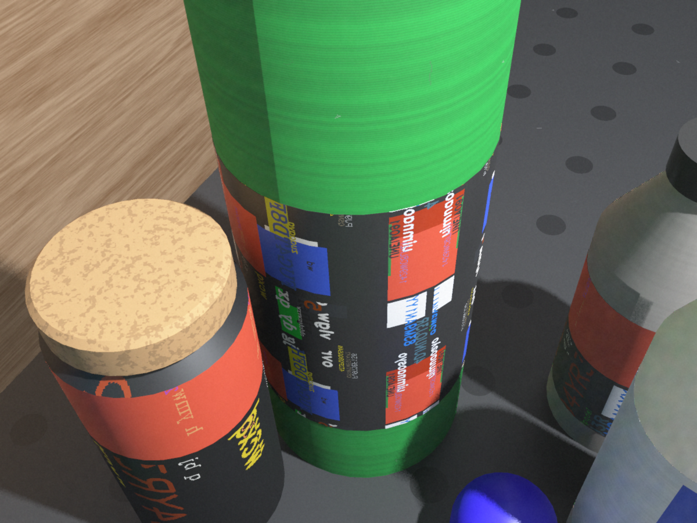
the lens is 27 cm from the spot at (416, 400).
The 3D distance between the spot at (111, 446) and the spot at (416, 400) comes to 11 cm.
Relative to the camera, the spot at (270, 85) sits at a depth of 16.7 cm.
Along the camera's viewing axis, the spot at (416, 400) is 27 cm out.
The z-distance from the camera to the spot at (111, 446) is 22.1 cm.
